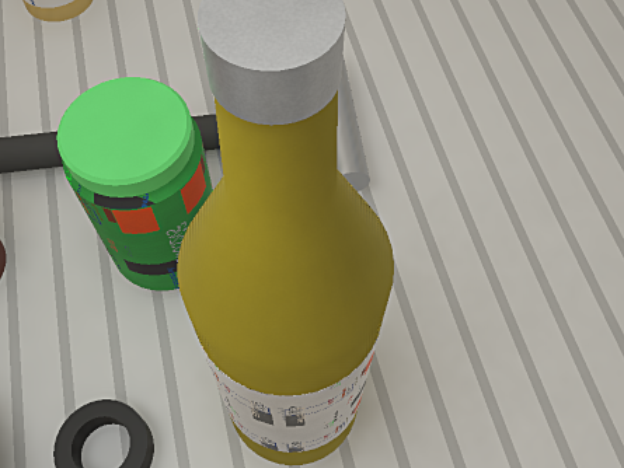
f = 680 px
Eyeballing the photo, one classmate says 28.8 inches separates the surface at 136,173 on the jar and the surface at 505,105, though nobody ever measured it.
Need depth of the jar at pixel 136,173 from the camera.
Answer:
~12.8 inches.
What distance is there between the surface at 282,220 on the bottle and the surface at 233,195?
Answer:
~0.6 inches.
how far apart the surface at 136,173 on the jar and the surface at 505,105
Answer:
~11.7 inches.
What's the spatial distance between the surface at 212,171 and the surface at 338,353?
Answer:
~11 inches.
